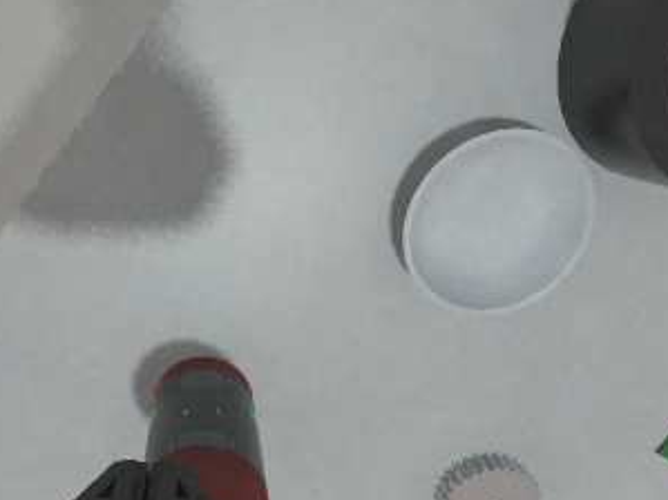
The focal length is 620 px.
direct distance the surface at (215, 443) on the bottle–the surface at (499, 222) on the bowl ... 6.4 in
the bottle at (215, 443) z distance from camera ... 8.8 in
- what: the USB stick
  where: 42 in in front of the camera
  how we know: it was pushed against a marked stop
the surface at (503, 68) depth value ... 11.5 in
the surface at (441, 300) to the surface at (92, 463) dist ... 7.6 in
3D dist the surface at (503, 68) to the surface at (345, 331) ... 5.1 in
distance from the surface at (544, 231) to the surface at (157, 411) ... 7.5 in
